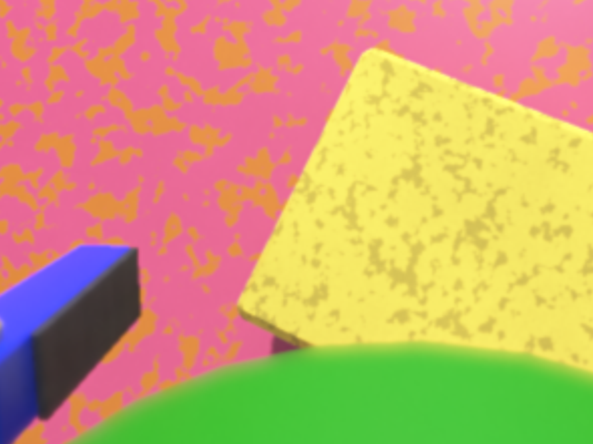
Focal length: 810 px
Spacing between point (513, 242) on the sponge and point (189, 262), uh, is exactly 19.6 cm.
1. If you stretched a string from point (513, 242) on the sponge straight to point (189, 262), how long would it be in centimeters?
19.6 cm.
